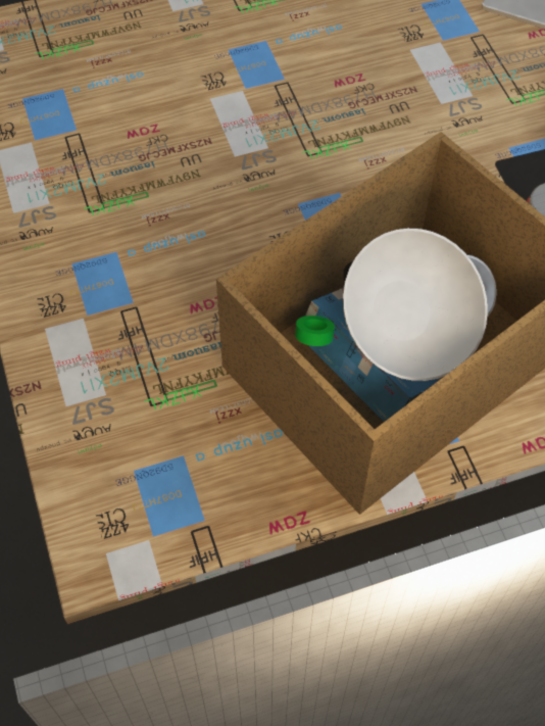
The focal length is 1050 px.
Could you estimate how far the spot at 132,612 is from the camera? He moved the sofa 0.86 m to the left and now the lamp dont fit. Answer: About 2.2 m.
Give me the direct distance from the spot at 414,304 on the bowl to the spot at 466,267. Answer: Estimated: 0.08 m.
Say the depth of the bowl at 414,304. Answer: I'd estimate 1.4 m.
